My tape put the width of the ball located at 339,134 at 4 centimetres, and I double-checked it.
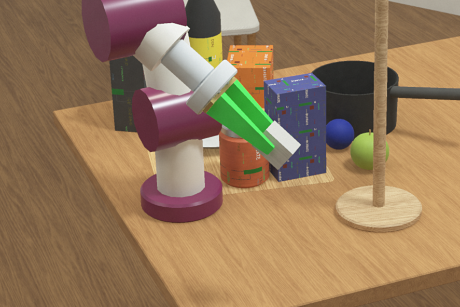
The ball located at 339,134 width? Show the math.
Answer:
Actual span ≈ 4.0 cm (from the question)
So the width is 4.0 cm.
